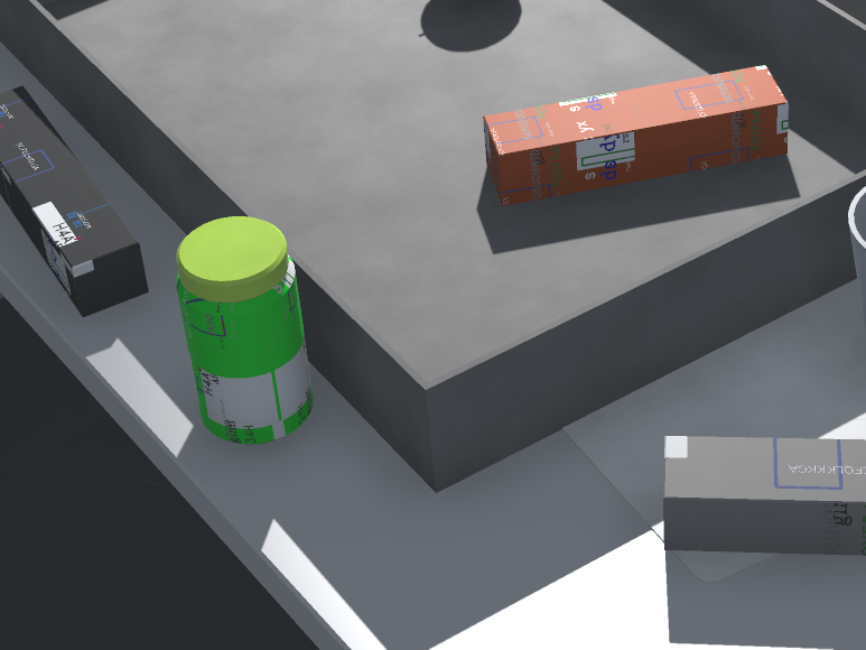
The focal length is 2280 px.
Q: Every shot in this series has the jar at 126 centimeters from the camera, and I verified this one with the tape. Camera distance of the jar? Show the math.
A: Depth = 126.0 cm (as stated)
Answer: 126.0 cm
